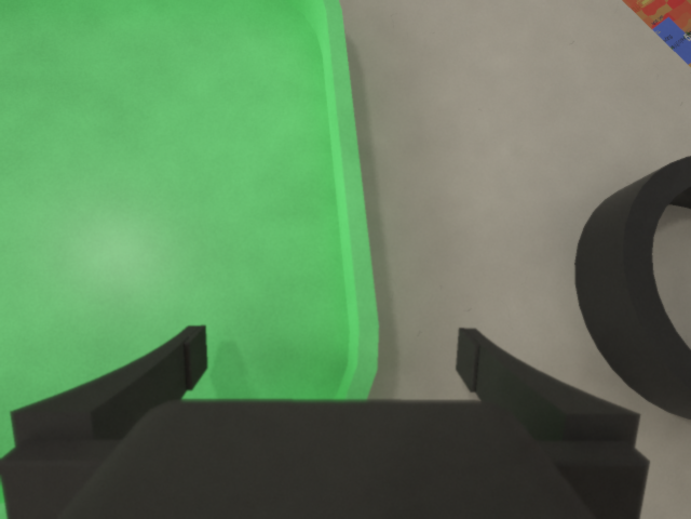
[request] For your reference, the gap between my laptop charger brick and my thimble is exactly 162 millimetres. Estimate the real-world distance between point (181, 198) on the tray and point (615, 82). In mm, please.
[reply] approx. 197 millimetres
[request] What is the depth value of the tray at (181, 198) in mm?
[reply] approx. 141 millimetres
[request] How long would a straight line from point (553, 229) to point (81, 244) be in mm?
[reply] approx. 174 millimetres
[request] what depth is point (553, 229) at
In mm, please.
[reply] approx. 159 millimetres
